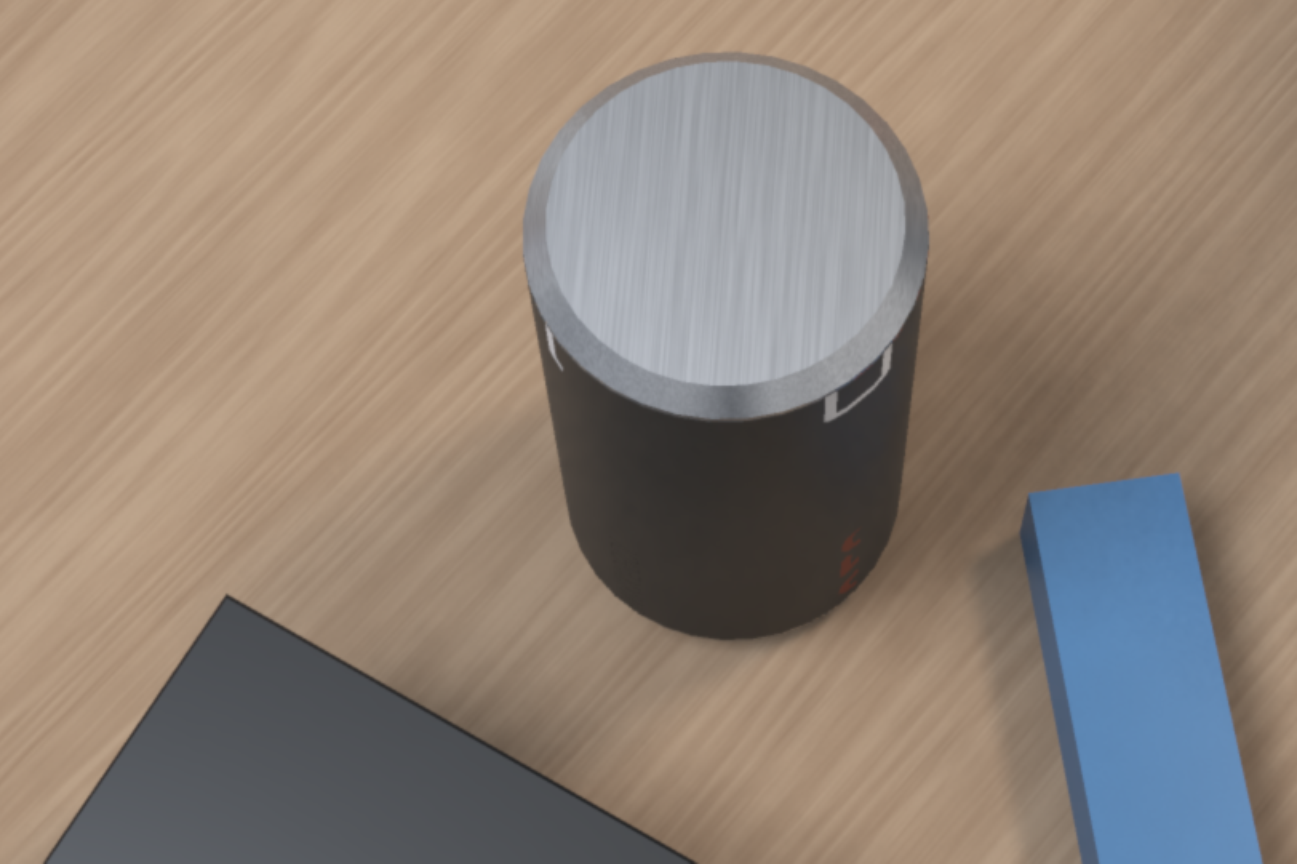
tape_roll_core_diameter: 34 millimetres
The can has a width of 62 millimetres.
